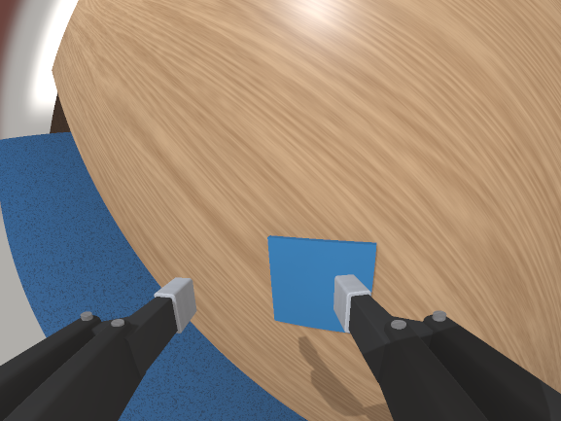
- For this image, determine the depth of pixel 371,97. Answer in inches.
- ~7 inches.
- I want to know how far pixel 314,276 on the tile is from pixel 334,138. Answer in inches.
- ~5 inches.
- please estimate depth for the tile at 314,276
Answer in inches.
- ~9 inches.
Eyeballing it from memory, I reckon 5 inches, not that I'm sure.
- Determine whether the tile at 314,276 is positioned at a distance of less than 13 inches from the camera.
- Yep.
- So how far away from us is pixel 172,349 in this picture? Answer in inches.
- ~20 inches.
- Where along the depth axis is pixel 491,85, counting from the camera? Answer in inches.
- ~5 inches.
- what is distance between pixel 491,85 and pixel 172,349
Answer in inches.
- ~30 inches.
